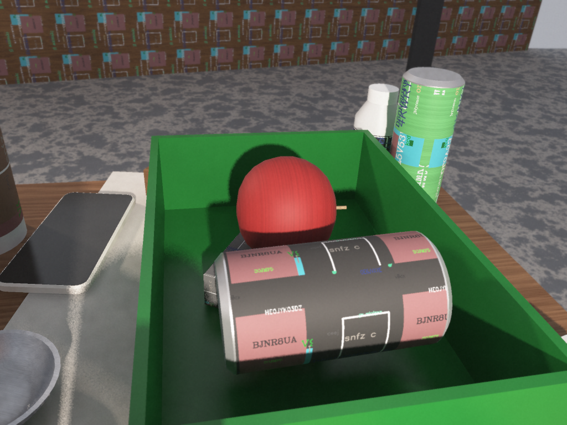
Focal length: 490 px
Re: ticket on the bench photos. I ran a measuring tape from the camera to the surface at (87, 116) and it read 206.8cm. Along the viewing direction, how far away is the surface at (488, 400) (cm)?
14.9cm
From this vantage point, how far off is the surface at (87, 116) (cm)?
206.8cm
